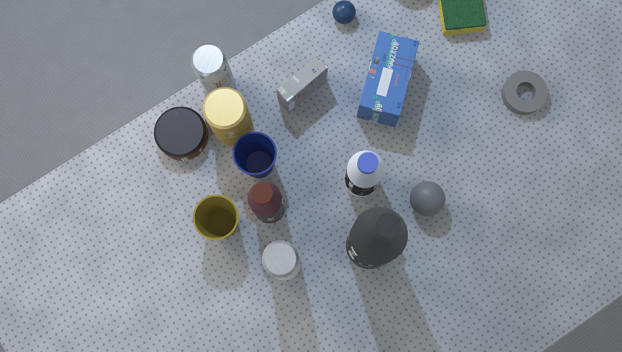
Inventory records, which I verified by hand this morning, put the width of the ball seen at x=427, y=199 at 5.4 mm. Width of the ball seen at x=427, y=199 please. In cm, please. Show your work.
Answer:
5.4 mm can't be right, so I'll go by the picture.
Distance ≈ 107.7 cm
Edges: (409, 198), (444, 198)
Size in pixels = 444 - 409 = 35 px
Focal length ≈ 690 px
Real size = distance · size in pixels / focal length = 107.7 · 35 / 690 = 5.5 cm
